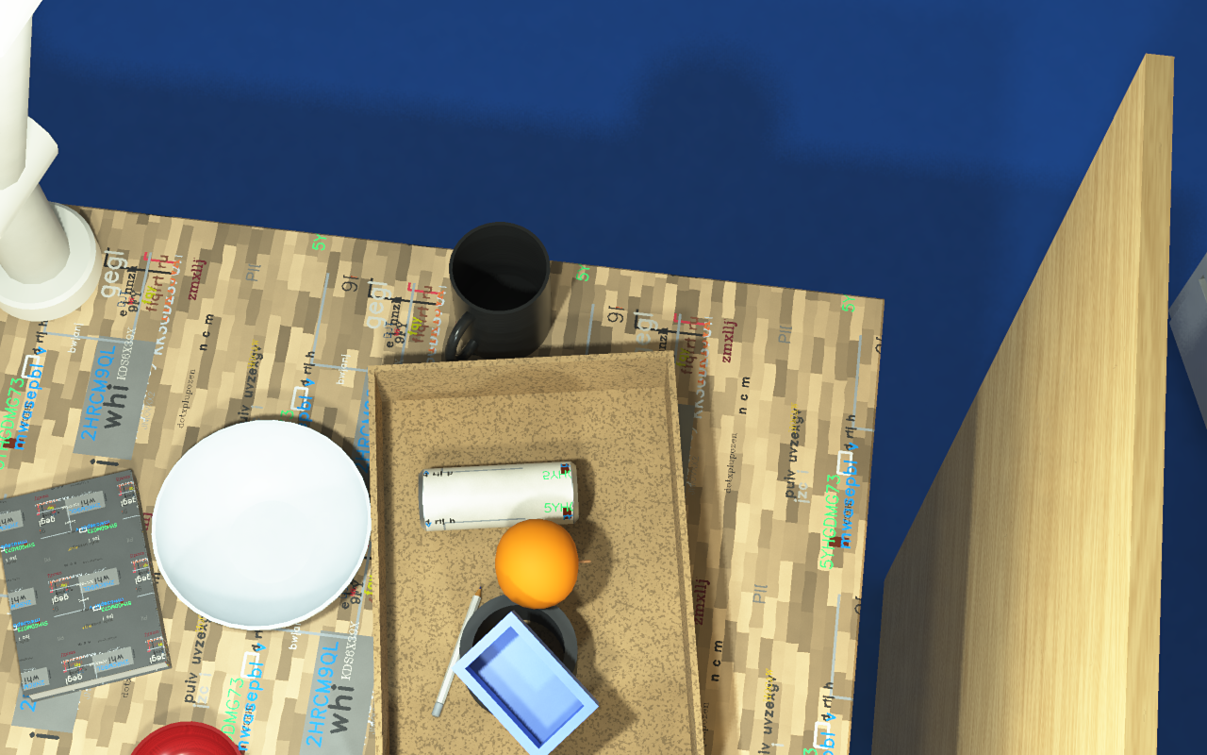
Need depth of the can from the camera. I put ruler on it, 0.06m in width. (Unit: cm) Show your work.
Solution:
Actual size ≈ 6.0 cm (given)
Endpoints: (496, 466), (499, 527)
Size in pixels = sqrt((499 - 496)^2 + (527 - 466)^2) = 61 px
Focal length ≈ 2100 px
Depth = focal length * actual size / size in pixels = 2100 * 6.0 / 61 = 206.6 cm
